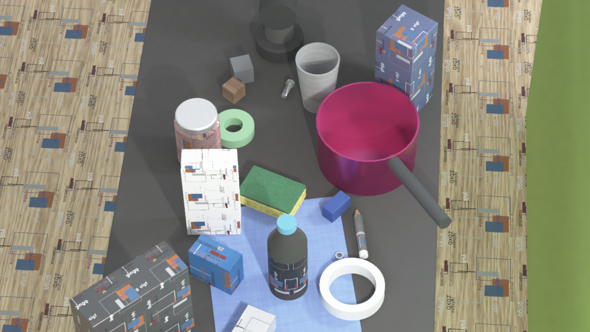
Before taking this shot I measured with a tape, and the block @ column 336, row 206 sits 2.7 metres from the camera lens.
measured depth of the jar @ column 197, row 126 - 2.7 metres
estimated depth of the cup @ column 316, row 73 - 2.85 metres
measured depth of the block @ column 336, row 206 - 2.7 metres
